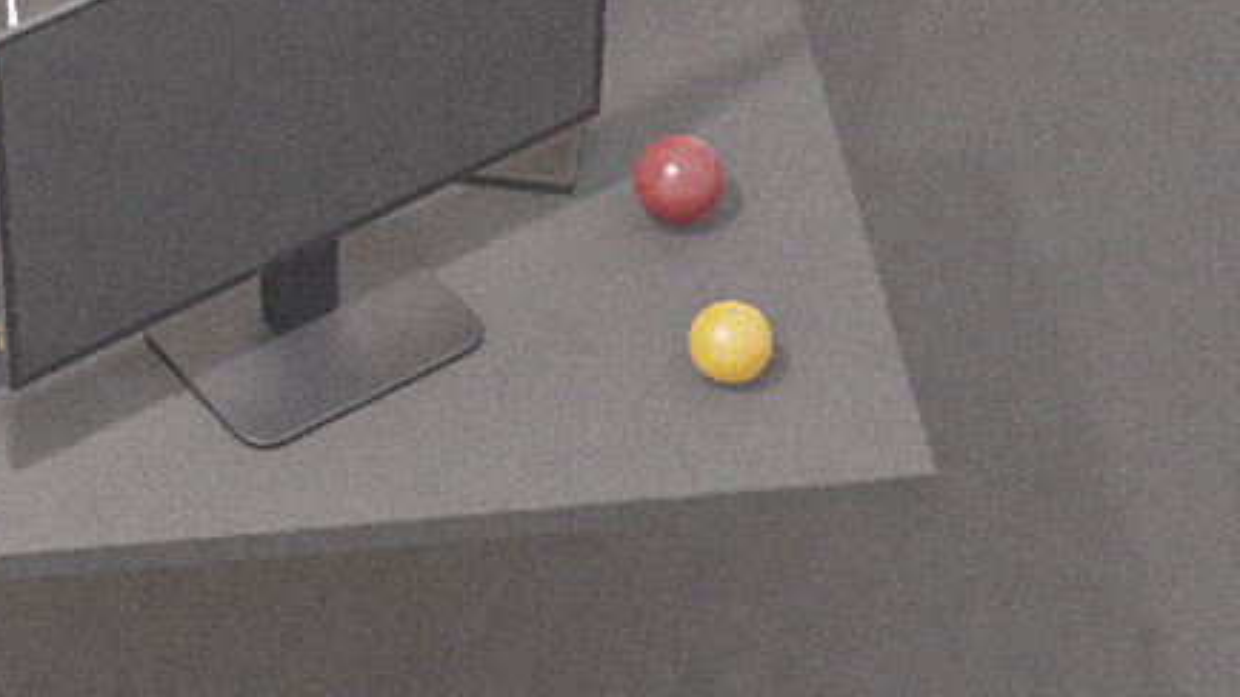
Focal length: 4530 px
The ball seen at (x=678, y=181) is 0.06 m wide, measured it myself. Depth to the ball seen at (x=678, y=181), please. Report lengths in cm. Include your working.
Actual size: about 6.0 cm (given)
Edge pixels: (635, 179), (721, 179)
Size in pixels = 721 - 635 = 86 px
Distance from the camera = focal length * actual size / size in pixels = 4530 * 6.0 / 86 = 316.0 cm
